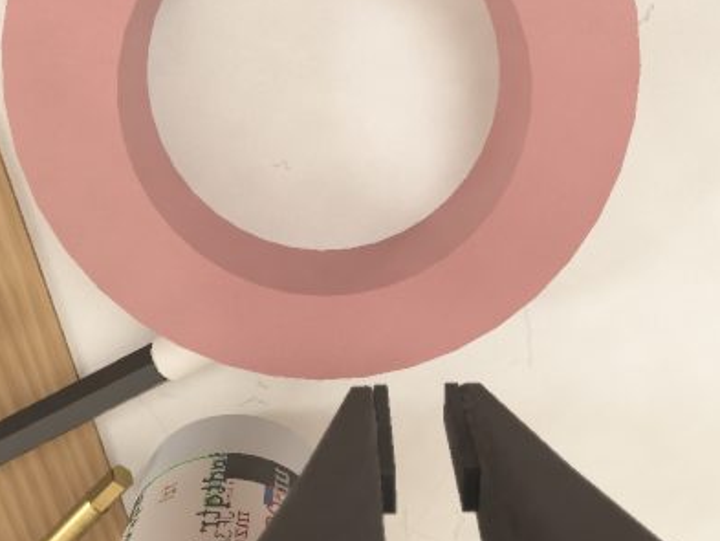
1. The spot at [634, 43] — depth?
~12.3 cm
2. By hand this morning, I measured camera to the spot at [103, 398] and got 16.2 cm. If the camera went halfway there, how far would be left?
8.1 cm
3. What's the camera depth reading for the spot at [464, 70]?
~14.7 cm
